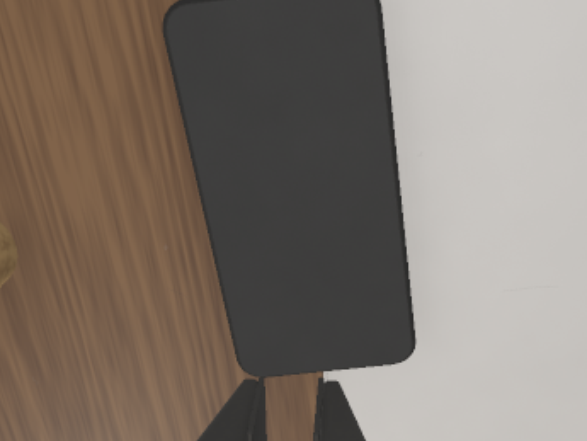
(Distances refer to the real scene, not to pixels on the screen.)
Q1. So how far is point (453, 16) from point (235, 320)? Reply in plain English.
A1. Going straight from point (453, 16) to point (235, 320) covers 0.144 m.

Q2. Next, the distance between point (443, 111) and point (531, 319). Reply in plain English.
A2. Going straight from point (443, 111) to point (531, 319) covers 0.099 m.

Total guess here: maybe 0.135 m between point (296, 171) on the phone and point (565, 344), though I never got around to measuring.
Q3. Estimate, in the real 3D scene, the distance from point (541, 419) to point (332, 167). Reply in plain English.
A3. As the crow flies, point (541, 419) to point (332, 167) is 0.156 m.

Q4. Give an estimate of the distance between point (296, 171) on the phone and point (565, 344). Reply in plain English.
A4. Measured point to point, point (296, 171) on the phone and point (565, 344) are 0.14 m apart.

